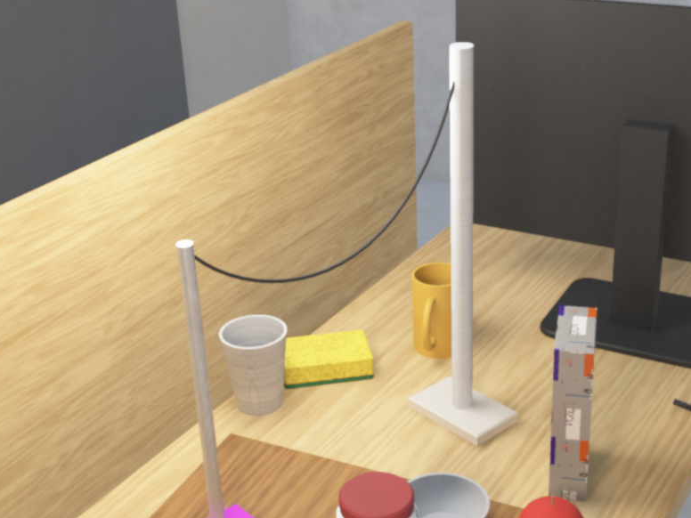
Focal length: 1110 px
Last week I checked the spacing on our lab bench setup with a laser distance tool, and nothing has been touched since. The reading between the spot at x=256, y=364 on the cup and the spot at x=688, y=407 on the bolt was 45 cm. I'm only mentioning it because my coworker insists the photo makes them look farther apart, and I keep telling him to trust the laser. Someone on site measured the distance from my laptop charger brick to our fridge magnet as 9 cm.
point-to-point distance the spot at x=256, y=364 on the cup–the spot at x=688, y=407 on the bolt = 45 cm.
